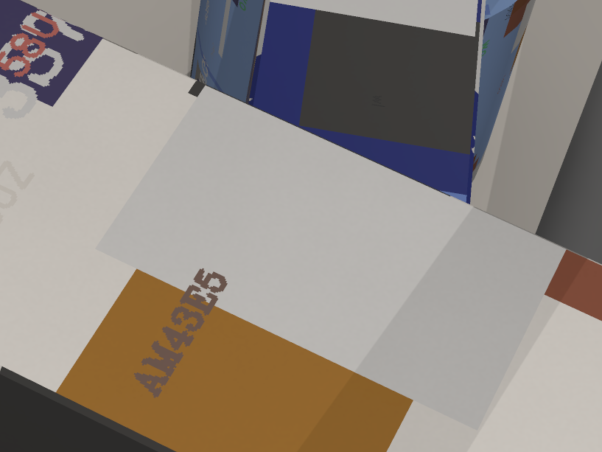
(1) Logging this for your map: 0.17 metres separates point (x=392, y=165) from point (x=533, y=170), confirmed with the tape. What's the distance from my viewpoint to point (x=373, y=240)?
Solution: The depth is 0.22 metres.
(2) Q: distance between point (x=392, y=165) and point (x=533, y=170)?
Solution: 0.17 metres
